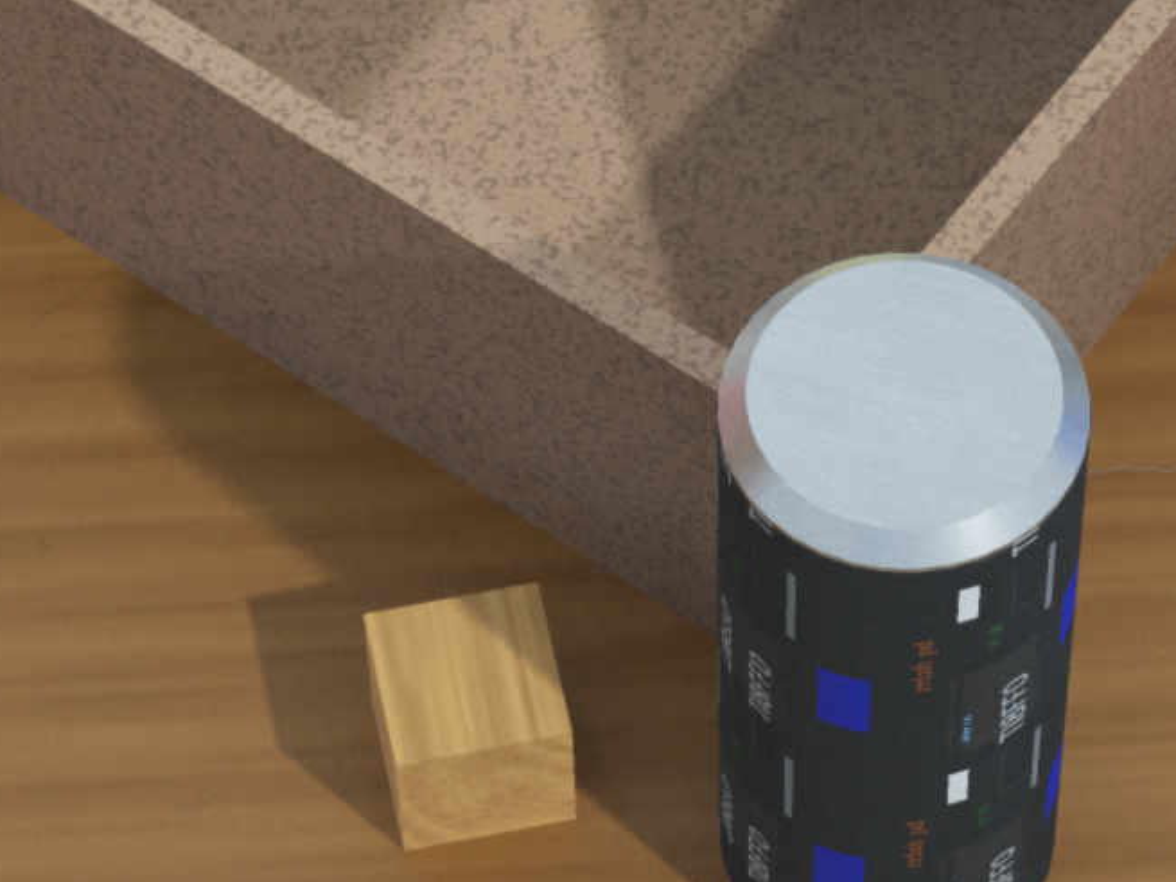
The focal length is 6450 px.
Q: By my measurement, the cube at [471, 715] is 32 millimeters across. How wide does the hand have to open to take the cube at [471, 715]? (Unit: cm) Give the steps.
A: Real span ≈ 3.2 cm (from the question)
Answer: 3.2 cm
